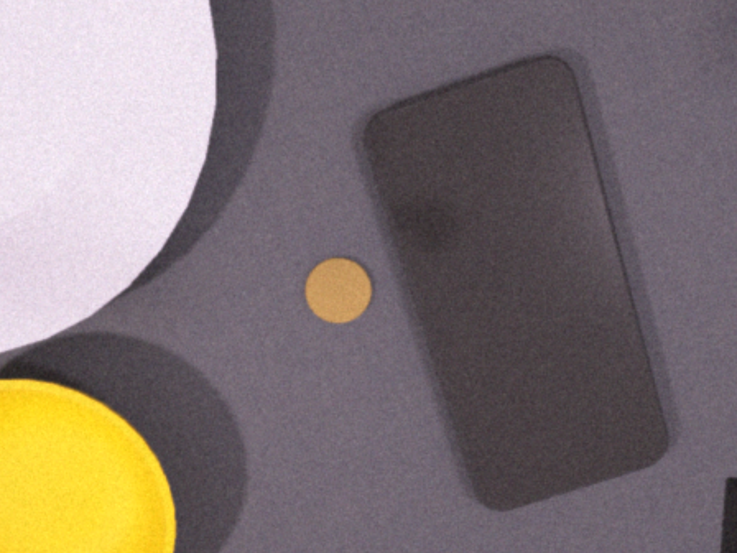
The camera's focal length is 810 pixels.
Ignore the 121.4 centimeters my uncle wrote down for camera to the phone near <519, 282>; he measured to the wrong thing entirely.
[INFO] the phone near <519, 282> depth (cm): 27.5
